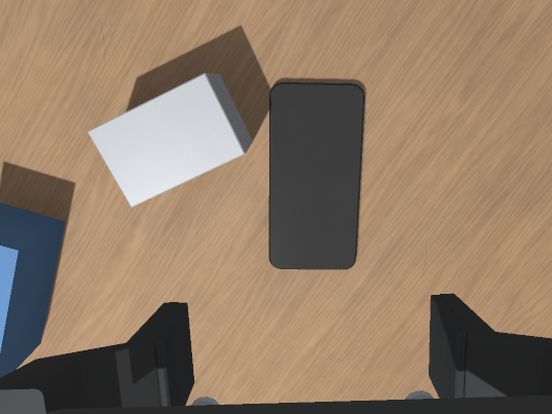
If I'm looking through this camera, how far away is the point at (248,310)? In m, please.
Estimated at 0.425 meters.
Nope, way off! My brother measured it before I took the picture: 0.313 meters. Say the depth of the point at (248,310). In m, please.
0.313 meters from the camera.
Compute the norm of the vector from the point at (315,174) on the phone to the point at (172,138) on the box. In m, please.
I get 0.086 meters.
